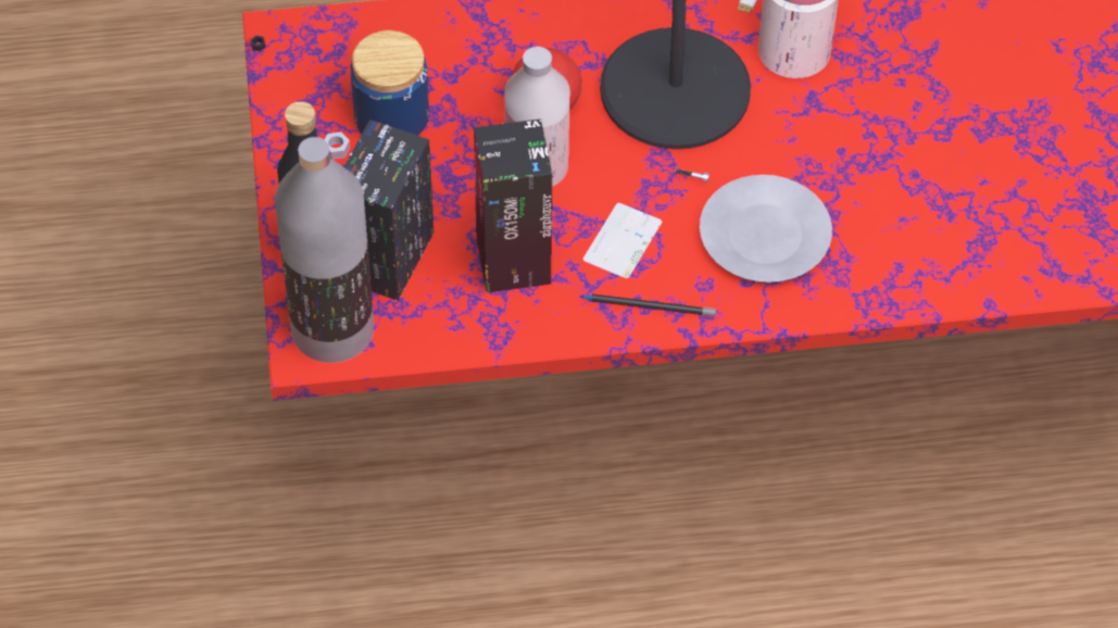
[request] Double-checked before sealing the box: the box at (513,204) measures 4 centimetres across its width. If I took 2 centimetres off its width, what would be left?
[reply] That comes to 2 centimetres.
